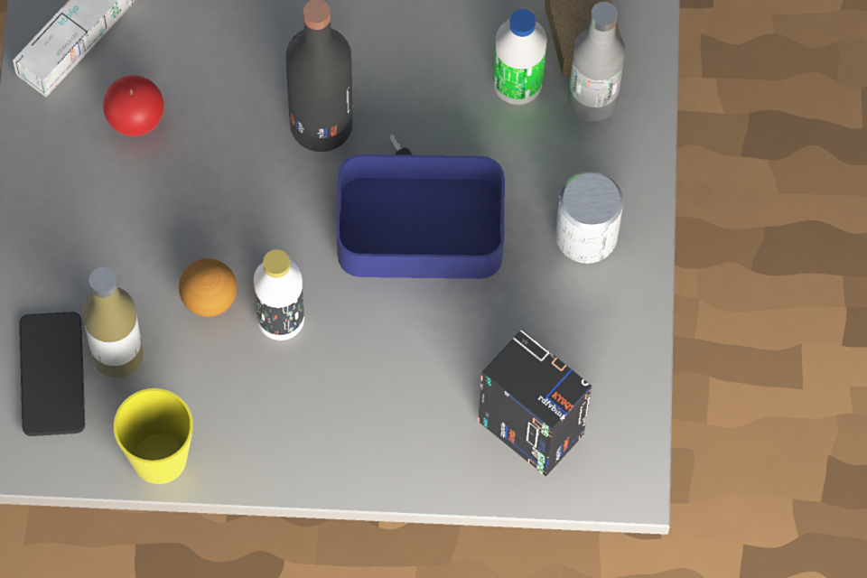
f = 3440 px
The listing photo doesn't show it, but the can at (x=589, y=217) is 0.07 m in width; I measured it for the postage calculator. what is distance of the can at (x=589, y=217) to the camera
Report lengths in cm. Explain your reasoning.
Real size = 7.0 cm (given)
Endpoints: (558, 212), (619, 221)
Size in the image = √((619 − 558)² + (221 − 212)²) = 62 px
Distance = focal length × real size ÷ size in the image = 3440 × 7.0 ÷ 62 = 388.4 cm
